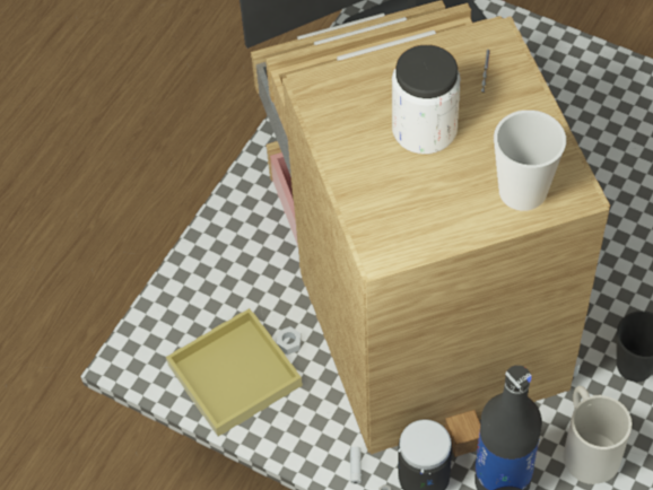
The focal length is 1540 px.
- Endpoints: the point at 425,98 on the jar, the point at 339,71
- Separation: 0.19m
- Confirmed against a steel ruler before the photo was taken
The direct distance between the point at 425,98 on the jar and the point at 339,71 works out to 0.19m.
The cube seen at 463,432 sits 2.04m from the camera.
